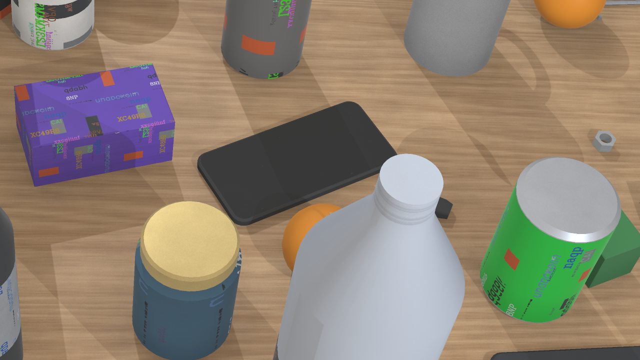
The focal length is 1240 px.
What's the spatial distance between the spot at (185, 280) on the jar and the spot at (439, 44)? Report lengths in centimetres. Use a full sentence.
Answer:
The 3D distance between the spot at (185, 280) on the jar and the spot at (439, 44) comes to 36.4 centimetres.
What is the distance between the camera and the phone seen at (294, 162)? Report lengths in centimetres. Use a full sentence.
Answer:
In camera coordinates, the phone seen at (294, 162) has a depth of 96.2 centimetres.
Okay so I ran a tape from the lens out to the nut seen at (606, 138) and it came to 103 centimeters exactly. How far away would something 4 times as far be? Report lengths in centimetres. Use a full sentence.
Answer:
That would be 412 centimetres.
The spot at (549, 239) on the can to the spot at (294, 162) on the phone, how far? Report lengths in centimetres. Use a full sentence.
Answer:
The vector from the spot at (549, 239) on the can to the spot at (294, 162) on the phone has a length of 22.3 centimetres.
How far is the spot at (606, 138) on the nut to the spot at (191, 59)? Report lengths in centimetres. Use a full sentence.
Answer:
Going straight from the spot at (606, 138) on the nut to the spot at (191, 59) covers 35 centimetres.
